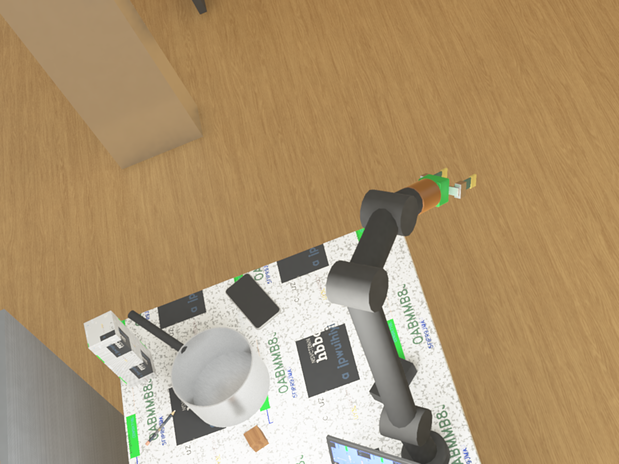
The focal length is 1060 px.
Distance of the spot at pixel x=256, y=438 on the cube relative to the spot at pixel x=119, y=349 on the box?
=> 0.38 m or so.
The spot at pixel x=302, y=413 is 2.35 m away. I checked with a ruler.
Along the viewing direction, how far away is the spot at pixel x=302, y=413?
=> The depth is 2.35 m.
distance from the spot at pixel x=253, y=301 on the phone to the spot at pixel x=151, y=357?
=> I get 0.28 m.
